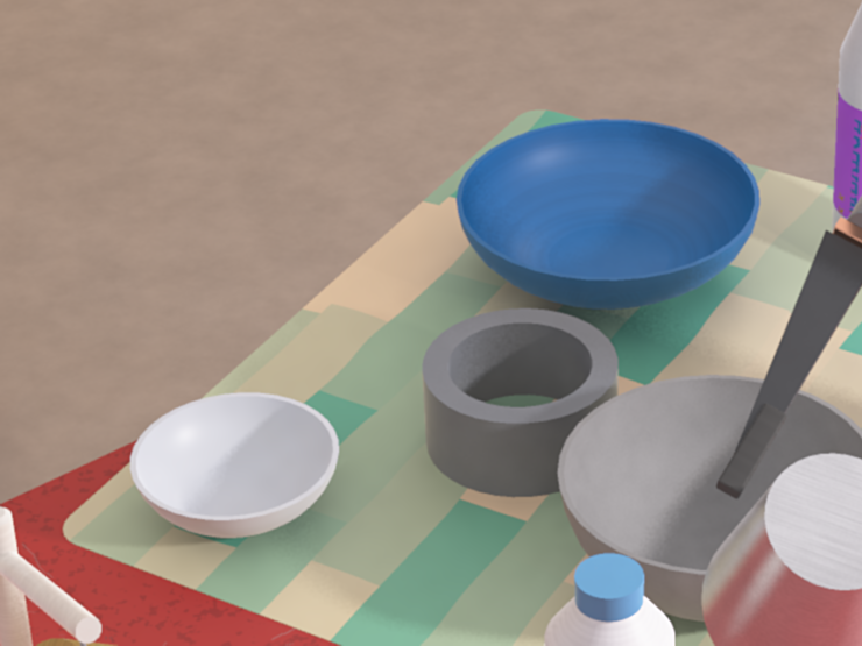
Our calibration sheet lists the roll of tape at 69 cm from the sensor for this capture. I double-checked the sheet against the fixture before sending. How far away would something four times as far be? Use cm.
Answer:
276 cm.
